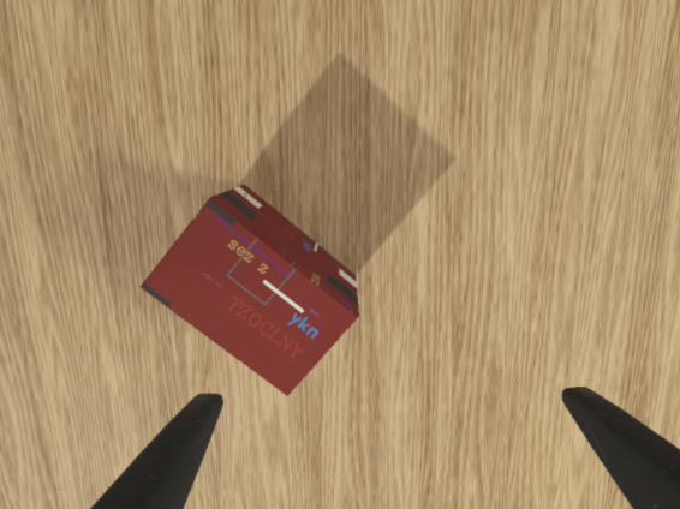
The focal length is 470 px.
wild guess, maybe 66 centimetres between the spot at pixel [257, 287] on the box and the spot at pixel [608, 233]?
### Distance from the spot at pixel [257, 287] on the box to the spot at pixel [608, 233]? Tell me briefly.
Estimated: 19.6 centimetres.

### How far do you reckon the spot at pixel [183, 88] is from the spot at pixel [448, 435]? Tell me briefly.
~25 centimetres

